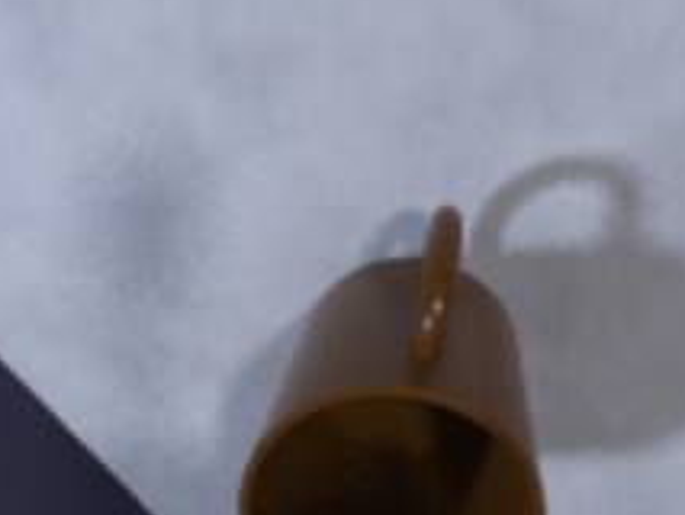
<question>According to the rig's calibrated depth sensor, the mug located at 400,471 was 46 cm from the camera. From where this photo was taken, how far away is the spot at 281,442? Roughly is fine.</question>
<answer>about 39 cm</answer>
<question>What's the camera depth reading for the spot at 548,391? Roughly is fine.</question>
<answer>about 46 cm</answer>
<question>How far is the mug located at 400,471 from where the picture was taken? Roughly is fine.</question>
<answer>46 cm</answer>
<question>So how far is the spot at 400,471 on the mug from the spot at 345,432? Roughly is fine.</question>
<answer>about 4 cm</answer>
